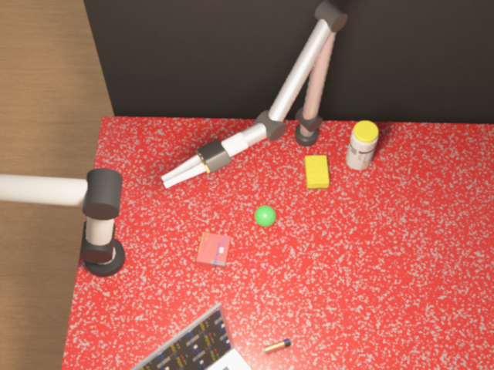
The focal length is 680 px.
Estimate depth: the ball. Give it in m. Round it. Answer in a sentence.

The camera sees the ball at a depth of 1.8 m.

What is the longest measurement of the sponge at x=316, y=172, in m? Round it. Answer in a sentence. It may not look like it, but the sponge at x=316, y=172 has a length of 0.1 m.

The true length of the sponge at x=316, y=172, not its pixel size, is 0.1 m.

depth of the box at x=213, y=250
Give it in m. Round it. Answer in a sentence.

The camera is separated from the box at x=213, y=250 by 1.9 m.

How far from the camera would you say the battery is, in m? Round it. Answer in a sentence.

The range from the camera to the battery is 1.7 m.

